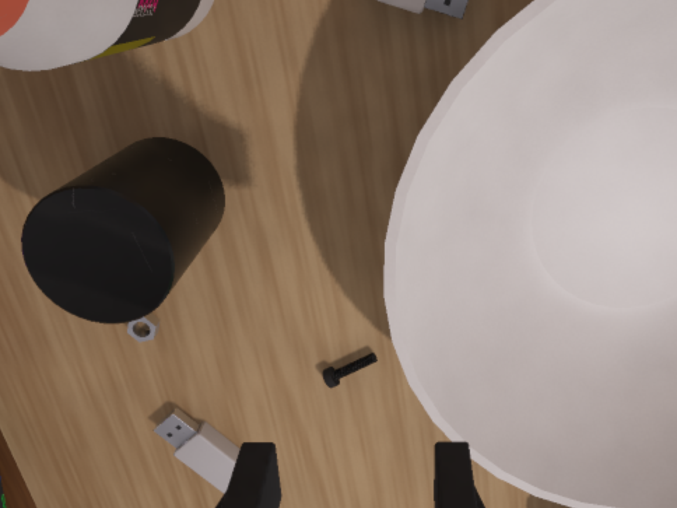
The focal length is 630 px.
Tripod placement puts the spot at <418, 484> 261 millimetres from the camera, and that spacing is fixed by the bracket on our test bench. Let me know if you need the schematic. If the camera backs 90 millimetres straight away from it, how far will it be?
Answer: 351 millimetres.
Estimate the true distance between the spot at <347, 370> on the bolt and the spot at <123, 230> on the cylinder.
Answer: 103 millimetres.
